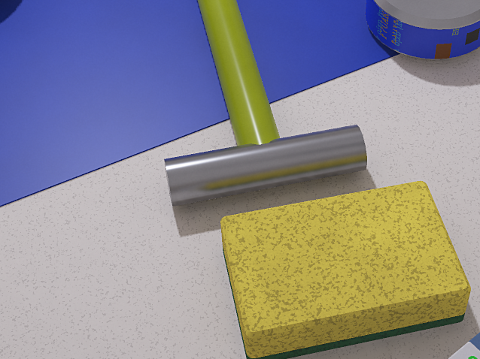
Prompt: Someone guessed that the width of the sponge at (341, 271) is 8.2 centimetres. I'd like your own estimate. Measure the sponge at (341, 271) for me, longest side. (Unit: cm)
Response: 11.2 centimetres.

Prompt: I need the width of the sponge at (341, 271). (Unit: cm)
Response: 7.6 centimetres.

